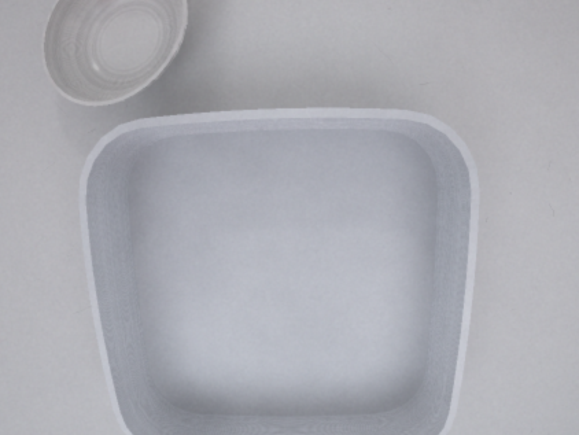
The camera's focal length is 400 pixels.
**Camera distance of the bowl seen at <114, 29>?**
The distance between the lens and the bowl seen at <114, 29> is 33cm.

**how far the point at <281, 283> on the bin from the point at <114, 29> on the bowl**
The segment joining the point at <281, 283> on the bin and the point at <114, 29> on the bowl has a length of 28.5cm.

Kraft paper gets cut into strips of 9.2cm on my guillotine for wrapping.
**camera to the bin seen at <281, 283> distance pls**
Relative to the camera, the bin seen at <281, 283> sits at a depth of 35.2cm.

